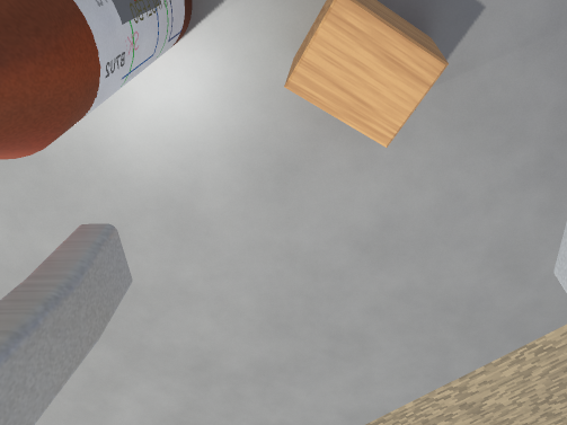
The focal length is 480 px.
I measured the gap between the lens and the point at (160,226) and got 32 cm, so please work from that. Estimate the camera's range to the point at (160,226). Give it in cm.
32
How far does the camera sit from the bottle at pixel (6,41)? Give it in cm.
12.5
